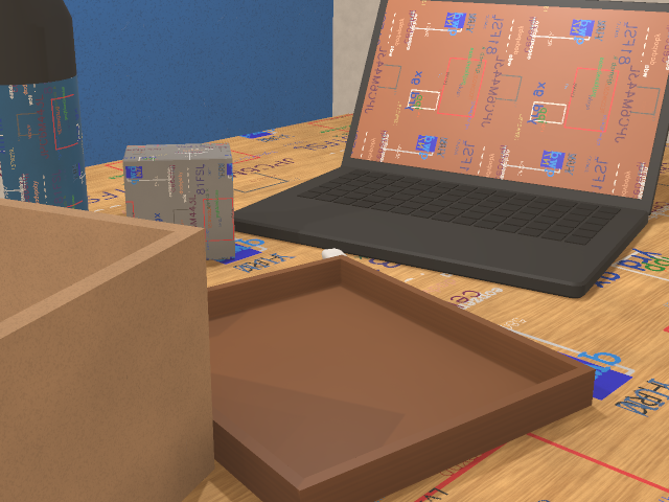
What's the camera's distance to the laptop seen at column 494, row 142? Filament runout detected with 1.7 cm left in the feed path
87.7 cm
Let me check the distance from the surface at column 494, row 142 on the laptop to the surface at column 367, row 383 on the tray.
42.3 cm
